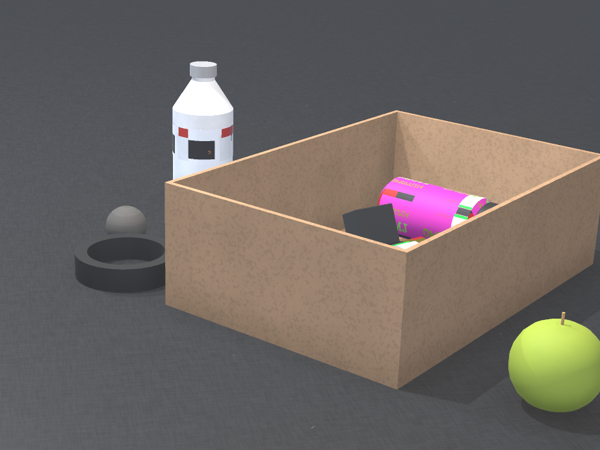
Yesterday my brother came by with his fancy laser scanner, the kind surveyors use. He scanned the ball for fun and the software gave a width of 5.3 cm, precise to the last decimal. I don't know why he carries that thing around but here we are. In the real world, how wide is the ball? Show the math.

Physical span = 5.3 cm (from the question)
Answer: 5.3 cm
